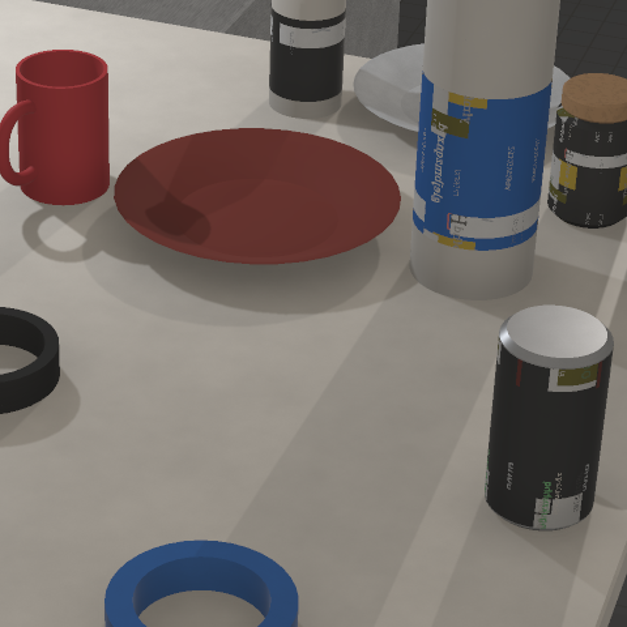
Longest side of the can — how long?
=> 0.4 ft
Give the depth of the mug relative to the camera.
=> 5.3 ft
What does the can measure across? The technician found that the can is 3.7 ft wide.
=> About 0.2 ft, going by the photo. Is 3.7 ft a typo?
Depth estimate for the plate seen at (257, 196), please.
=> 5.4 ft
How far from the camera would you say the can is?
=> 4.1 ft
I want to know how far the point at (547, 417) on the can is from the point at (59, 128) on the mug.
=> 1.7 ft
